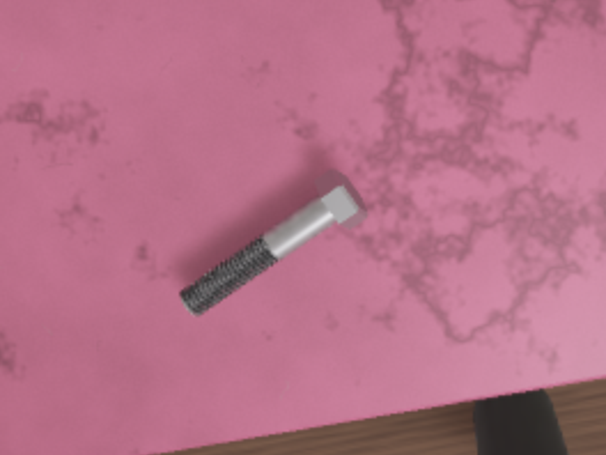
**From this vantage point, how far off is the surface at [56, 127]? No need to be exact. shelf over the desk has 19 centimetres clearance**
Seen from the camera, the surface at [56, 127] lies at a depth of 29 centimetres.

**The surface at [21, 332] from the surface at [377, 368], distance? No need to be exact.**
The surface at [21, 332] and the surface at [377, 368] are 11 centimetres apart.

